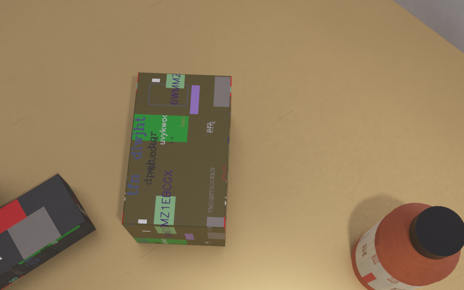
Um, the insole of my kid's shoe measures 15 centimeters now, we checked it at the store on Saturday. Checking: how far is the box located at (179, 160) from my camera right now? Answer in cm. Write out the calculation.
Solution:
Real size ≈ 7.1 cm
Edge pixels: (129, 156), (228, 161)
Size in the image = √((228 − 129)² + (161 − 156)²) = 99 px
Focal length ≈ 560 px
Distance from the camera = focal length × real size / size in the image = 560 × 7.1 / 99 = 40.2 cm
